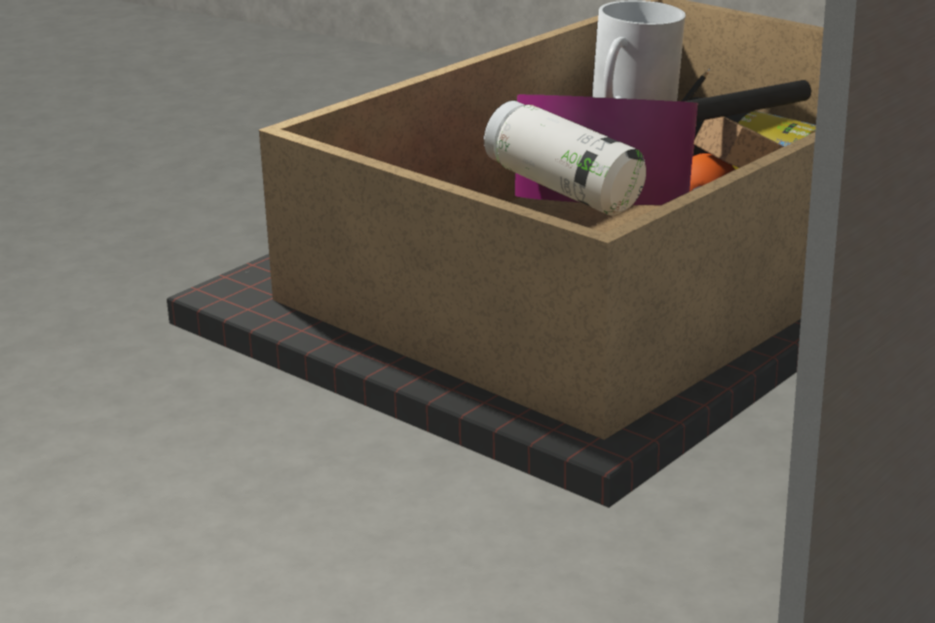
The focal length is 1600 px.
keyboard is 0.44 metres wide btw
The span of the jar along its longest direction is 0.15 metres.
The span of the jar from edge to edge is 0.06 metres.
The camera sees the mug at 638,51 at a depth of 1.64 metres.
